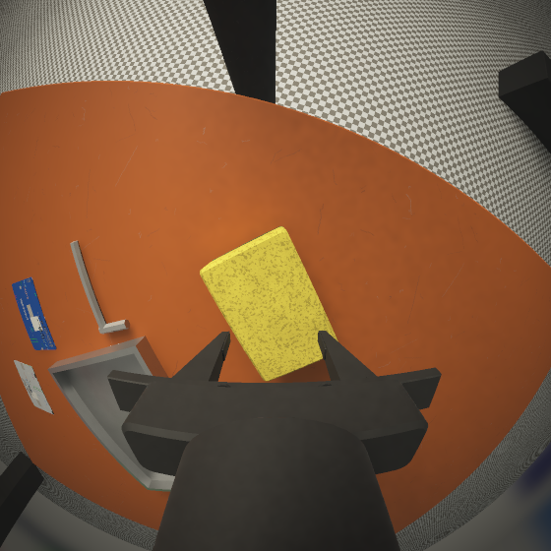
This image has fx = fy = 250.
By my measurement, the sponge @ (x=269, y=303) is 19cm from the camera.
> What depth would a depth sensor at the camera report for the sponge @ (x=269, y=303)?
That's 19cm.
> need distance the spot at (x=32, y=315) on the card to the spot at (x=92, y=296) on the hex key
I get 14.7cm.
